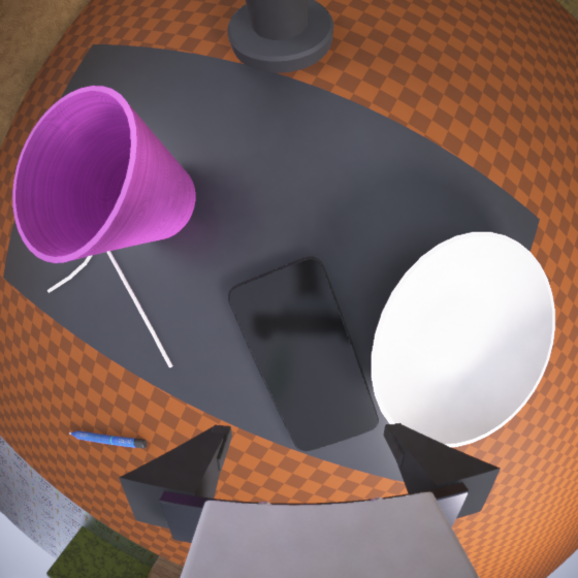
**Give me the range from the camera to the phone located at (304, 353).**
Approx. 21.9 centimeters.

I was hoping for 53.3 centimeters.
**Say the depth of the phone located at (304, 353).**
Approx. 21.9 centimeters.

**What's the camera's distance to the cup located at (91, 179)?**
Approx. 16.7 centimeters.

